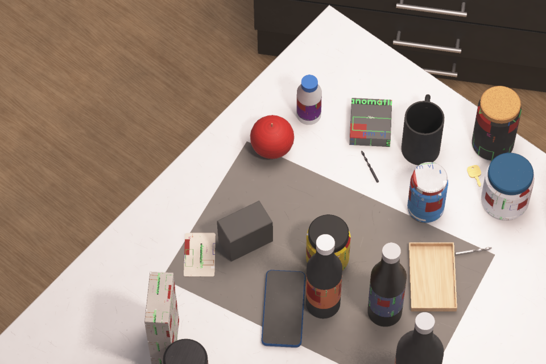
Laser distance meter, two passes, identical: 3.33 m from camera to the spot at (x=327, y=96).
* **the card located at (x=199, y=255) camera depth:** 3.17 m
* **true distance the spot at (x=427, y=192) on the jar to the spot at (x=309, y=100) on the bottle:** 0.29 m
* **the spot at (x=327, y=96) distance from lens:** 3.33 m
